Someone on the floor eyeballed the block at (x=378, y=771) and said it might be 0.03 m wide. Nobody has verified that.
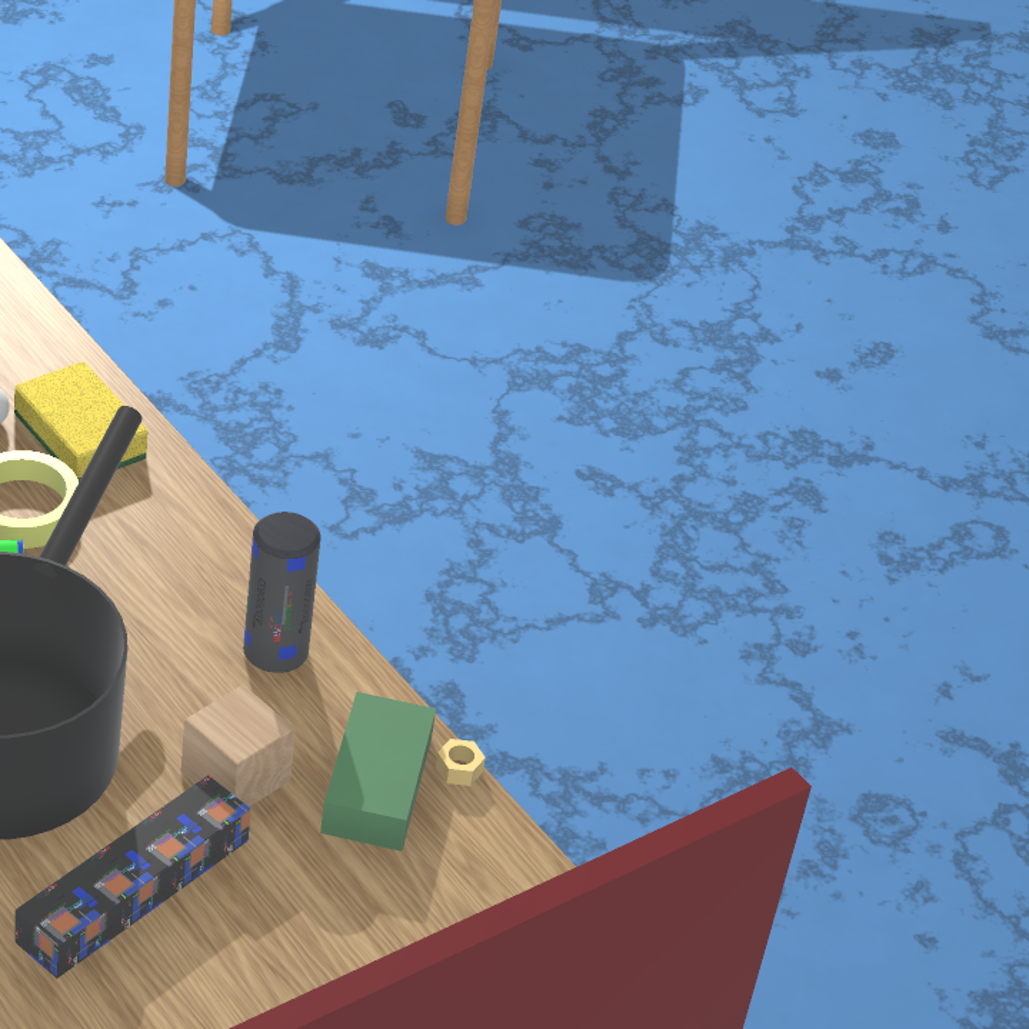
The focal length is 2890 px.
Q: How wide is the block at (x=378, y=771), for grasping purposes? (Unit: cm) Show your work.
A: Distance ~ 220.3 cm
Opposite edges: (336, 760), (419, 781)
Span in the image = sqrt((419 - 336)**2 + (781 - 760)**2) = 86 px
Physical span = distance * span in the image / focal length = 220.3 * 86 / 2890 = 6.6 cm
